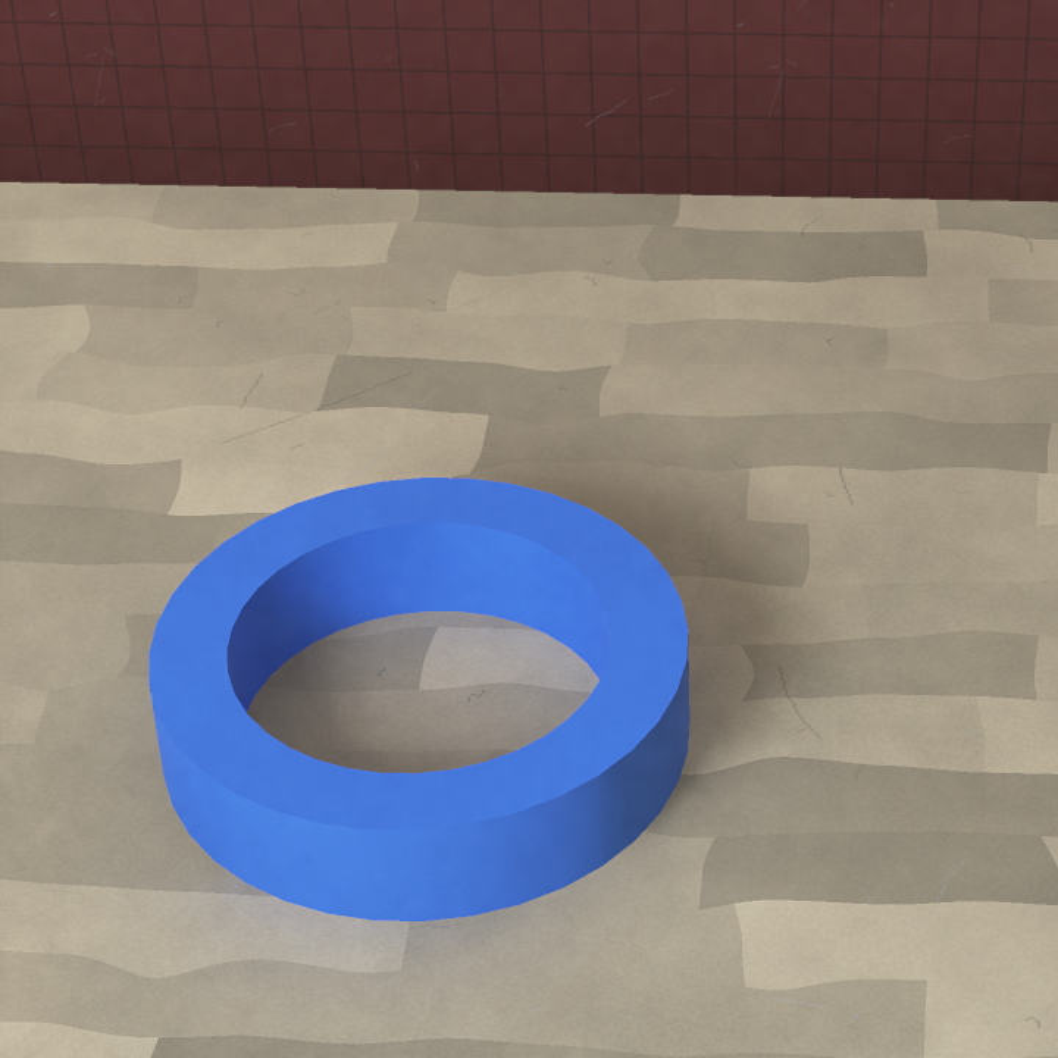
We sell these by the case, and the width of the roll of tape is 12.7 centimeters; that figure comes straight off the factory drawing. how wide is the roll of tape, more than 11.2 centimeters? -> Yep.
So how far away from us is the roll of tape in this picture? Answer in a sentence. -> The distance from the camera to the roll of tape is 71.4 centimeters.
